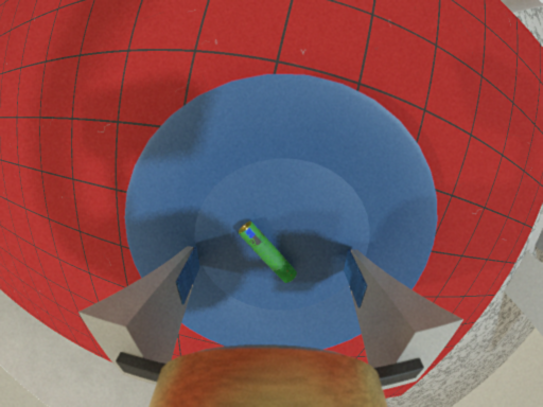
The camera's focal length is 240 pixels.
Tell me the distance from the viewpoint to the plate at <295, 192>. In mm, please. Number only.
127

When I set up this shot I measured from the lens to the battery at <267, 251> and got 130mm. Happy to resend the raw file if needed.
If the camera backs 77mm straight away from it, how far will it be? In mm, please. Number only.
207

